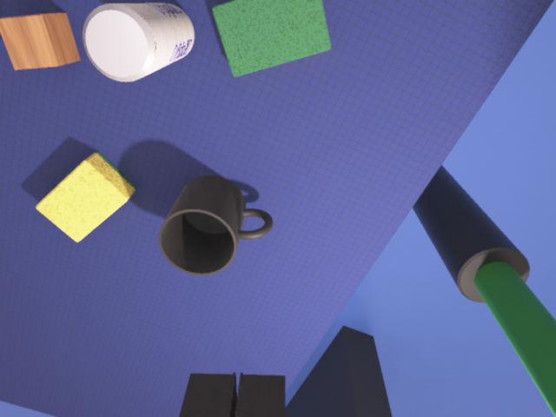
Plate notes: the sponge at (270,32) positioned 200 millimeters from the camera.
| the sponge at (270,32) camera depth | 200 millimeters |
